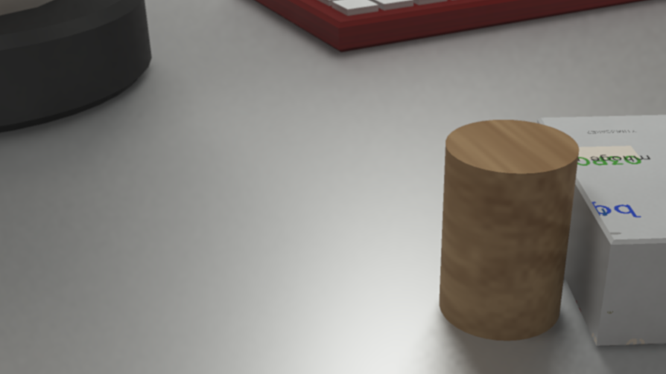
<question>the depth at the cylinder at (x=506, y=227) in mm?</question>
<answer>191 mm</answer>
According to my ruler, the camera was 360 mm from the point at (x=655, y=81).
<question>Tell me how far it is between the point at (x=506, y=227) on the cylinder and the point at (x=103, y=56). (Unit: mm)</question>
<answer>201 mm</answer>
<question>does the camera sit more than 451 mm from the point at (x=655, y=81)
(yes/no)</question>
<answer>no</answer>
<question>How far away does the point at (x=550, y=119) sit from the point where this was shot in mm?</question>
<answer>250 mm</answer>
